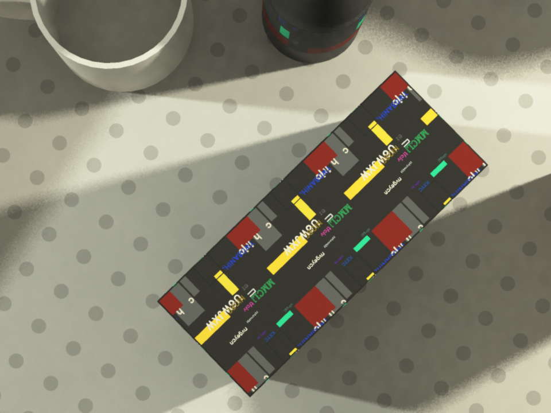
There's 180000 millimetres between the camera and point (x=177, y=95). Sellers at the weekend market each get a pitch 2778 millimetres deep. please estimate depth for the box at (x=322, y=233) 762 millimetres
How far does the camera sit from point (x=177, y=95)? It looks closer to 963 millimetres, so I'd double-check that 180000 millimetres.
